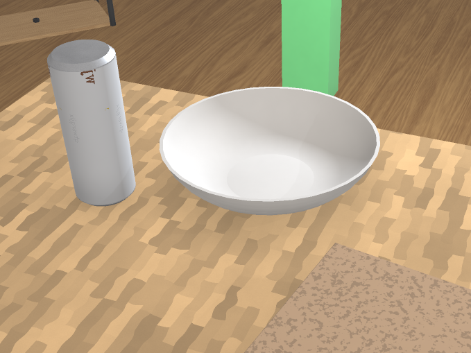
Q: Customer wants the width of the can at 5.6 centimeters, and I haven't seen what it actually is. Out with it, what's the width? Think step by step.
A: Depth ≈ 60.6 cm
Endpoints: (62, 129), (125, 116)
Size in pixels = sqrt((125 - 62)^2 + (129 - 116)^2) = 64 px
Focal length ≈ 750 px
True size = depth * size in pixels / focal length = 60.6 * 64 / 750 = 5.2 cm
